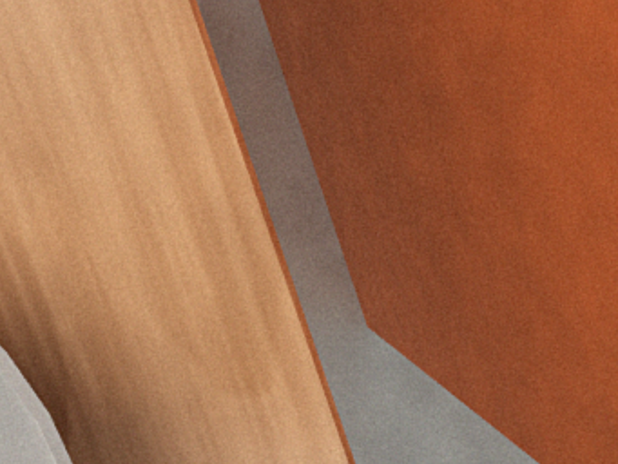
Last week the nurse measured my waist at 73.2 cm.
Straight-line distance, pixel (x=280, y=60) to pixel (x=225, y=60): 7.8 cm.
